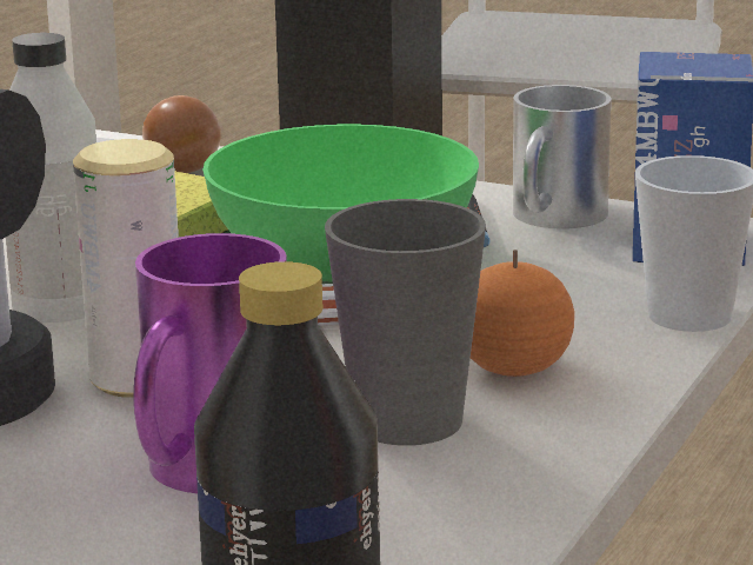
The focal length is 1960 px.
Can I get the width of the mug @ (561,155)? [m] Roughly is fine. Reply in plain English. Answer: My estimate is 0.06 m.
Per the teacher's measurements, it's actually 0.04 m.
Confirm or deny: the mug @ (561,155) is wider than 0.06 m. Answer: No.
